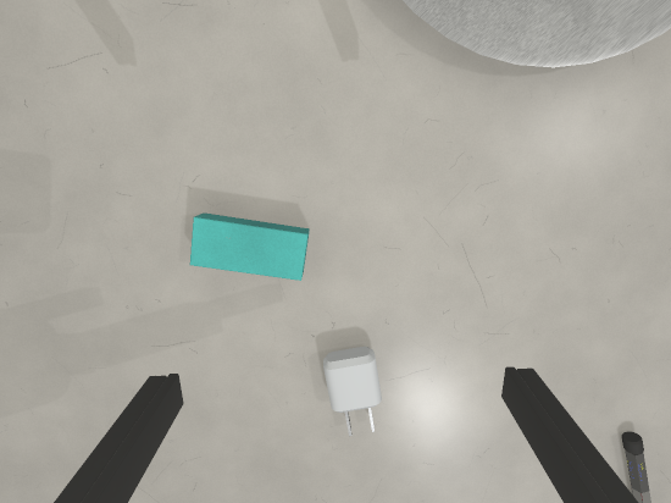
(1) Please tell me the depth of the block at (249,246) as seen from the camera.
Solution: 175 millimeters.
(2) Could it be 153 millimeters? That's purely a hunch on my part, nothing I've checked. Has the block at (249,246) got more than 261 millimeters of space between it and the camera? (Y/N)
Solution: N.
